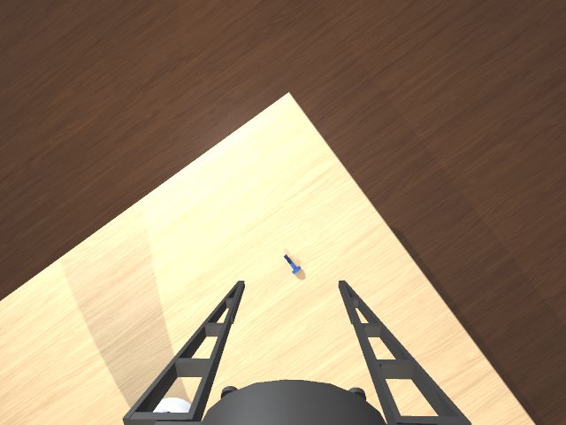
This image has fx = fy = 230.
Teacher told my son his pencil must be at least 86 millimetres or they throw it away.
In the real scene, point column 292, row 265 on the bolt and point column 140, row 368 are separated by 286 millimetres, point to point.
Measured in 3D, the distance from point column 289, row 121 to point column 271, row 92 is 800 millimetres.
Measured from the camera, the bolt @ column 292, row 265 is 346 millimetres away.
